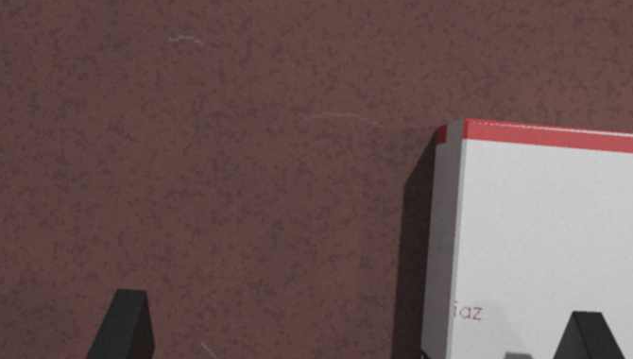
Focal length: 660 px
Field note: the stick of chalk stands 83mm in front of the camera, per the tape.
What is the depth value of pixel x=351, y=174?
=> 162mm
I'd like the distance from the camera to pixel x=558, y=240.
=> 141mm
